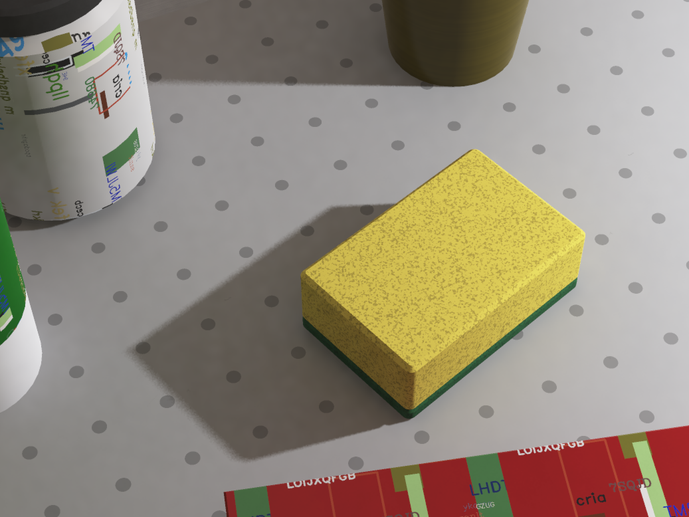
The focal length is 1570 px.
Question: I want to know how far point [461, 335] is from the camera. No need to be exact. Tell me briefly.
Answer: The z-distance from the camera to point [461, 335] is 0.61 m.

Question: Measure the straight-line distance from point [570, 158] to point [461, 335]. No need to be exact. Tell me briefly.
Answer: A string stretched from point [570, 158] to point [461, 335] would measure 0.14 m.

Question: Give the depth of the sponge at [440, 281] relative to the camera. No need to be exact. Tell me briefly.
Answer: The sponge at [440, 281] is at a depth of 0.63 m.

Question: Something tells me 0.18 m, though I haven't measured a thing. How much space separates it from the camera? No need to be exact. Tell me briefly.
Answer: The sponge at [440, 281] sits 0.63 m from the camera.

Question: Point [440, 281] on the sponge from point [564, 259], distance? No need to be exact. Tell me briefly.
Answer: The distance from point [440, 281] on the sponge to point [564, 259] is 0.05 m.

